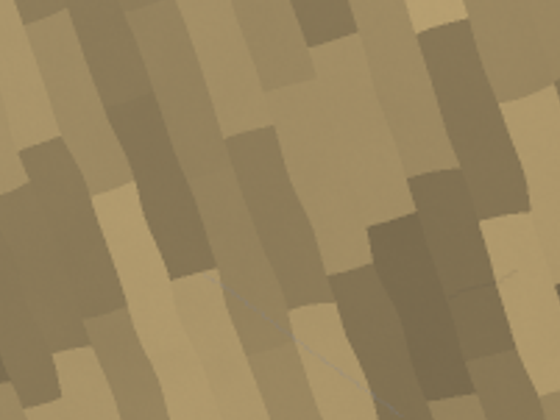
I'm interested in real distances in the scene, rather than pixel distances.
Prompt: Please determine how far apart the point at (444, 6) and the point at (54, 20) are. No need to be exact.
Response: Roughly 7 centimeters

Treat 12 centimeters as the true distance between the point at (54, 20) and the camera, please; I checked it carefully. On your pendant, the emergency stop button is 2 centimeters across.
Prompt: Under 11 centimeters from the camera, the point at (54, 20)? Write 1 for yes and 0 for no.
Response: 0

